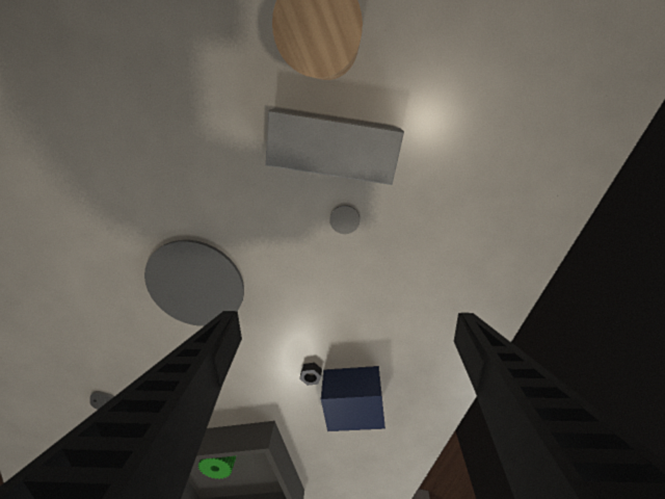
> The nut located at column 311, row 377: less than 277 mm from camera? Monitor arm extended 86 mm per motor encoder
No.
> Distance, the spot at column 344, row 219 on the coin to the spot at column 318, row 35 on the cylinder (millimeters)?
136 mm.
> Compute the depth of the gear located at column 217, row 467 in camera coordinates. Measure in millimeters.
391 mm.
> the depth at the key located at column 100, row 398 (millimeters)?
367 mm.
